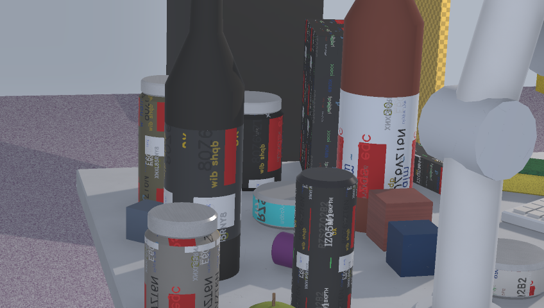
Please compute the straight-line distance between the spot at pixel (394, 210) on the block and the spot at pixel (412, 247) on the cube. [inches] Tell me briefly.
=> approx 3 inches
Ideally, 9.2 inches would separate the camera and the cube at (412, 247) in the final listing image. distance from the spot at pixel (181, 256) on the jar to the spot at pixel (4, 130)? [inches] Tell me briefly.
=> Approximately 151.7 inches.
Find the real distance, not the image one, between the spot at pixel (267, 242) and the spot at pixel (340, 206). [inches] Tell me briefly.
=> 10.2 inches
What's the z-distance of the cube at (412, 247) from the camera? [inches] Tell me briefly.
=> Maybe 40.4 inches.
